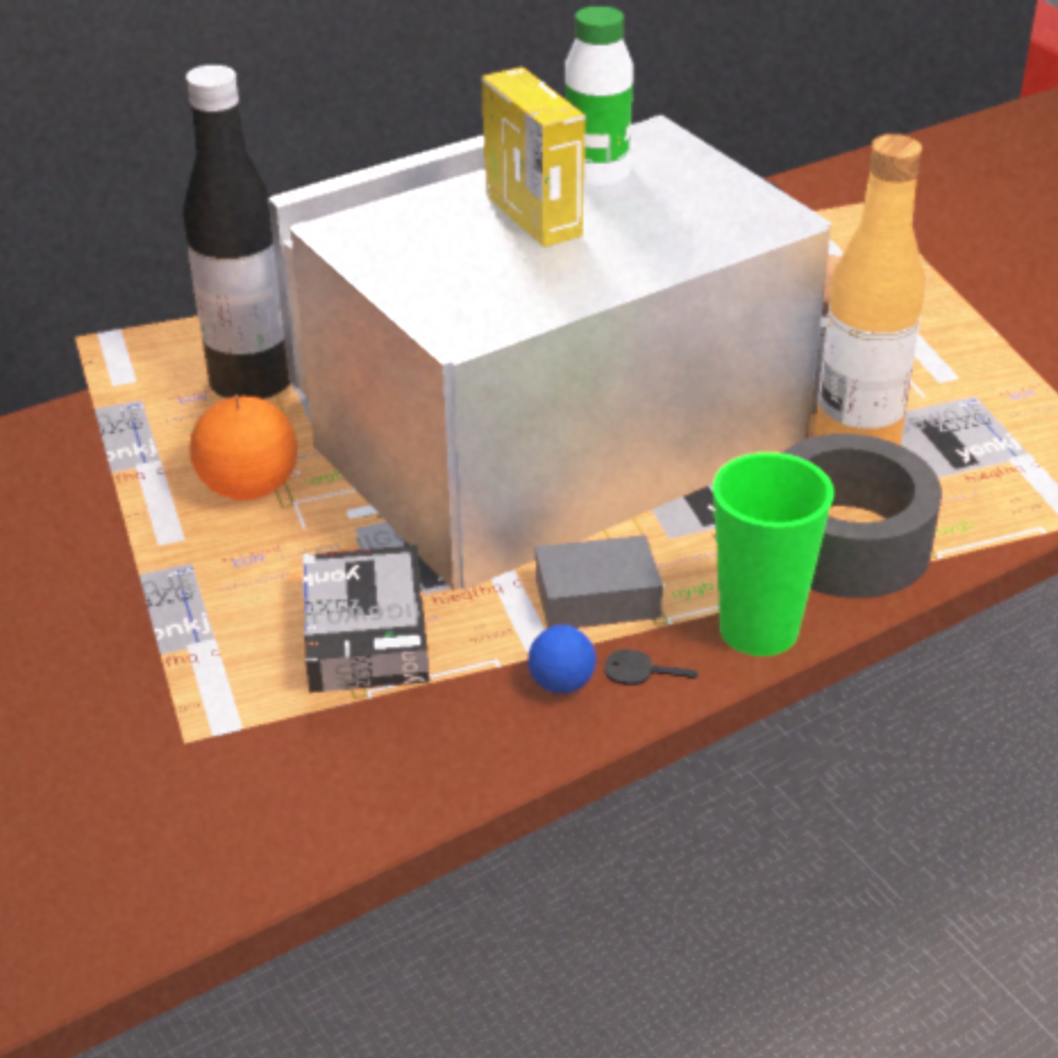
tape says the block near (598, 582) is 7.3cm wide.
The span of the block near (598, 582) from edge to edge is 7.3cm.
